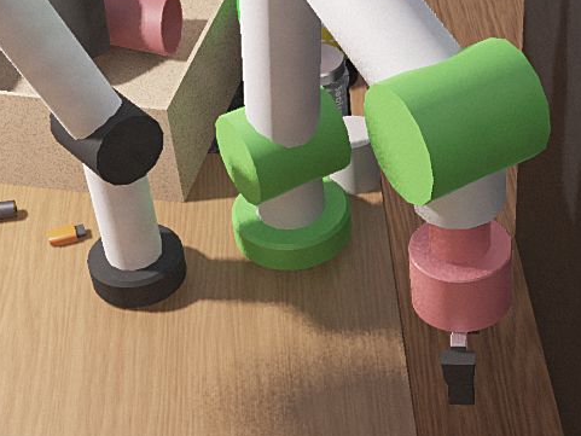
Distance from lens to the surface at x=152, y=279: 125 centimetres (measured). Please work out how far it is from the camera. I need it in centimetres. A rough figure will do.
125
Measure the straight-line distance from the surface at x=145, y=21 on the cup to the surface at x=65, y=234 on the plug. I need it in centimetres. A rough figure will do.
31
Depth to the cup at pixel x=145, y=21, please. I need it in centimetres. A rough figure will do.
152
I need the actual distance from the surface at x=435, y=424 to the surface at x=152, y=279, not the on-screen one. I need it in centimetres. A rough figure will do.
76
